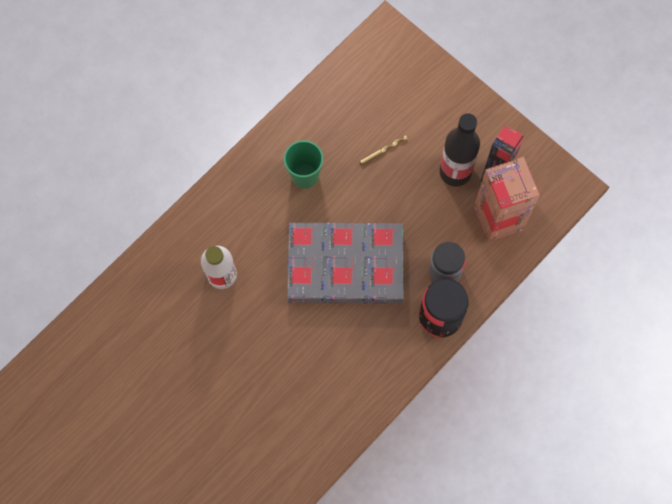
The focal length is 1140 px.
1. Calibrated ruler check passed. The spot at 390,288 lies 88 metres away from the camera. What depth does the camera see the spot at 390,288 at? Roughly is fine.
I think there's been a mix-up: it looks like 2 metres, not 88 metres.
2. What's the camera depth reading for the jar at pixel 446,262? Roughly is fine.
2 metres
